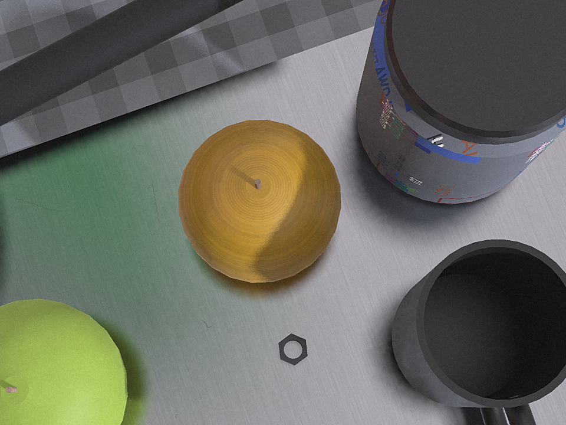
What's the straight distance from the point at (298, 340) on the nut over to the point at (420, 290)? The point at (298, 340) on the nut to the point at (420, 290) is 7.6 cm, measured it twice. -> 7.6 cm
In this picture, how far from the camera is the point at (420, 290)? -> 34.3 cm
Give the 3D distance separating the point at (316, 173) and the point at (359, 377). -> 8.3 cm
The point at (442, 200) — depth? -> 41 cm
